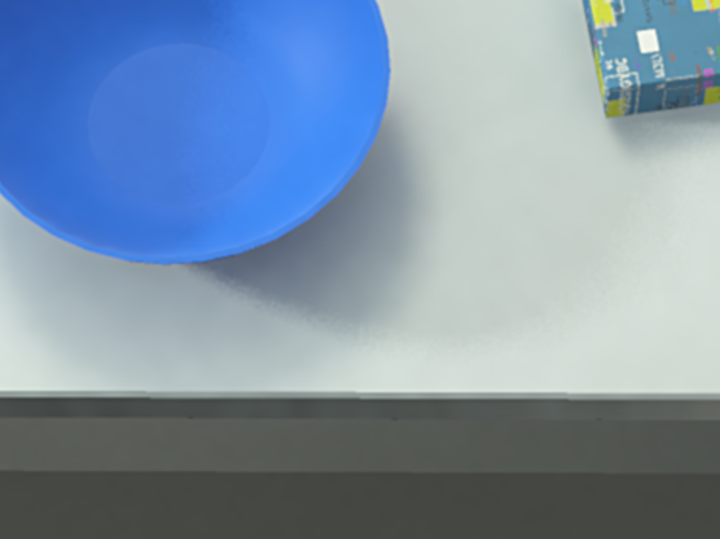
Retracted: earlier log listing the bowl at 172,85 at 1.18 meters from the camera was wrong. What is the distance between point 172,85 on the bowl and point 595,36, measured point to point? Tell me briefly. The vector from point 172,85 on the bowl to point 595,36 has a length of 0.19 meters.
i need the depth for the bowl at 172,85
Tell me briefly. The range from the camera to the bowl at 172,85 is 1.69 meters.
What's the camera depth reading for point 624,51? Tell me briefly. Point 624,51 has a depth from the camera of 1.67 meters.
